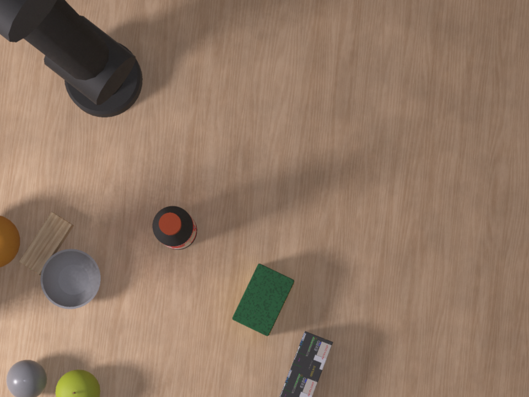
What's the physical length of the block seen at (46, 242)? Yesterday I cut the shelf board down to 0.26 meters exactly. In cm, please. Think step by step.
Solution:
Depth: about 188.8 cm
Opposite edges: (29, 268), (62, 218)
Apparent size = sqrt((62 - 29)^2 + (268 - 218)^2) = 60 px
Focal length: about 1310 px
True size = depth * apparent size / focal length = 188.8 * 60 / 1310 = 8.6 cm
